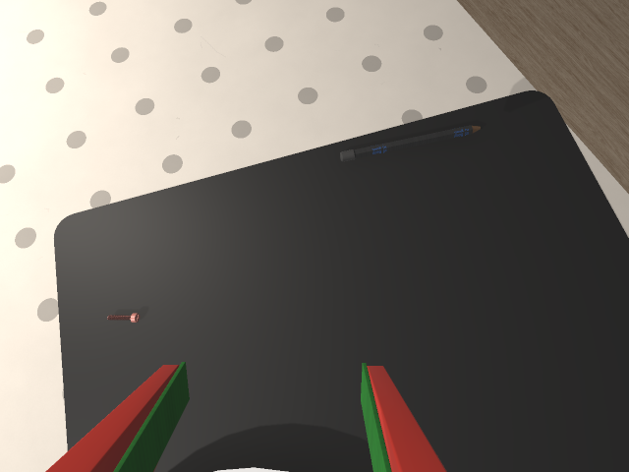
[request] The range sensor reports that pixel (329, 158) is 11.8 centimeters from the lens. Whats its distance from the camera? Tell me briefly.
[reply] From what you told me, 11.8 centimeters.
